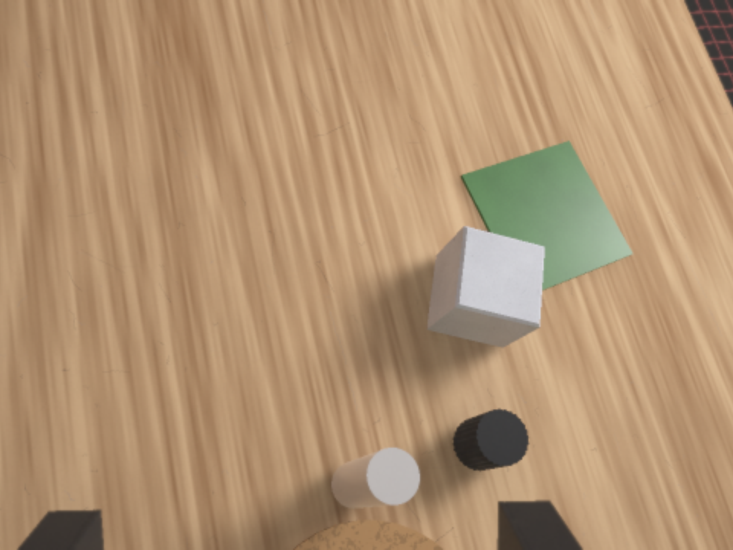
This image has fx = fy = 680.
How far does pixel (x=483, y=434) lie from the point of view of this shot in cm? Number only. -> 28.6
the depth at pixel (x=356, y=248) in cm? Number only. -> 33
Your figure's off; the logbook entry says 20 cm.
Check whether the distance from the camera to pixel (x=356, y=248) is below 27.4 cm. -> Yes
